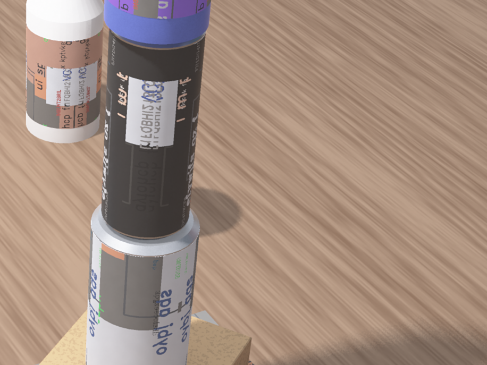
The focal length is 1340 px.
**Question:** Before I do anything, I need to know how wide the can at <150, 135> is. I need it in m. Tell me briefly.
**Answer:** The width of the can at <150, 135> is 0.052 metres.

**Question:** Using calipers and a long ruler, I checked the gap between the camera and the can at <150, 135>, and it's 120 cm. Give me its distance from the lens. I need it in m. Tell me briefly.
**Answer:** Along the camera's viewing axis, the can at <150, 135> is 1.2 metres out.

